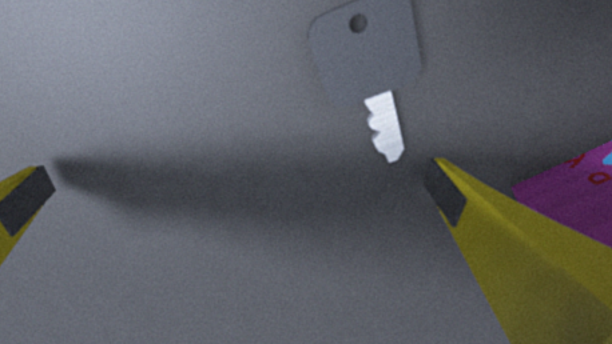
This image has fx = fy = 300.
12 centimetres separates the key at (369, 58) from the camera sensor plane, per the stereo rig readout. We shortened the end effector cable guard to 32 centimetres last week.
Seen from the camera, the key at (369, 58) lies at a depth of 12 centimetres.
